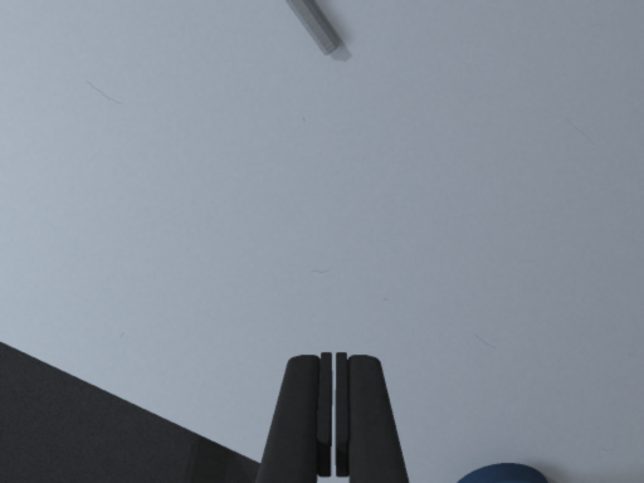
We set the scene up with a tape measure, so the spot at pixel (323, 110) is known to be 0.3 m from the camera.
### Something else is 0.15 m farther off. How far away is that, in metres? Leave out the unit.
0.45

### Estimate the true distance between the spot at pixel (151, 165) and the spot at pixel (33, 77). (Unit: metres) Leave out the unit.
0.075

